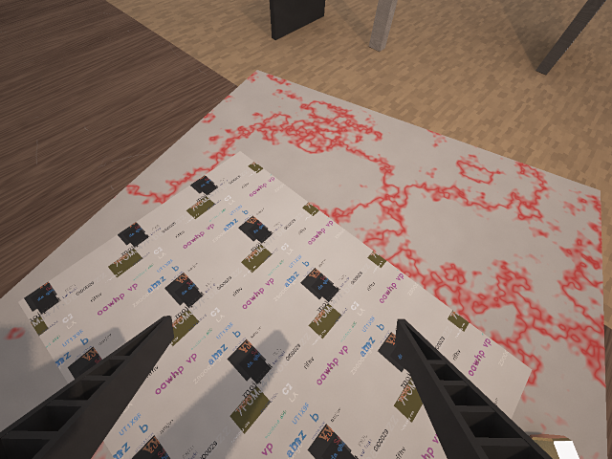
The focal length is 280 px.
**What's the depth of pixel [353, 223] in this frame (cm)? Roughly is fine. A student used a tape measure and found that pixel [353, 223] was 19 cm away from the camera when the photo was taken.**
According to the information above, 19 cm.

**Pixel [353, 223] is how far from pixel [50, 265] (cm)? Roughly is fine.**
I get 19 cm.

